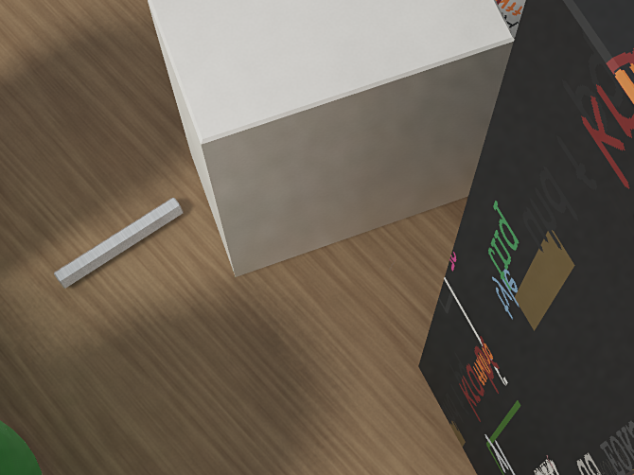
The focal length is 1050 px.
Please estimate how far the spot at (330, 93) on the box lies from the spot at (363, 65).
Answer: 12 millimeters
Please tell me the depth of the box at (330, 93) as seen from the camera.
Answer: 265 millimeters
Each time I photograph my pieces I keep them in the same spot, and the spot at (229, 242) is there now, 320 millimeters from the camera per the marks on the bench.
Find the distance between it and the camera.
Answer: 320 millimeters
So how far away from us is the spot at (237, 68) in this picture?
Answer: 265 millimeters
